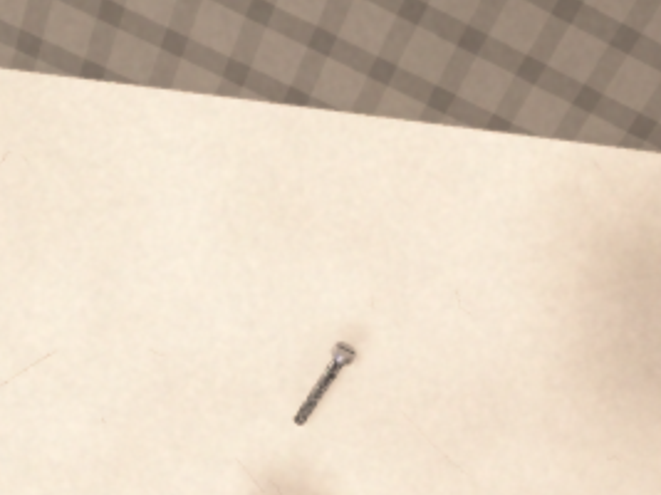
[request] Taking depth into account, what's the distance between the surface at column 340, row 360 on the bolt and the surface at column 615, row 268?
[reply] 61 millimeters
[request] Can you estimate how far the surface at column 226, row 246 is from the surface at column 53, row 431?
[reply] 69 millimeters
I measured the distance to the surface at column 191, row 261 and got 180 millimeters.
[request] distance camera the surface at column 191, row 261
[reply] 180 millimeters
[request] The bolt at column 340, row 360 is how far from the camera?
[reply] 182 millimeters
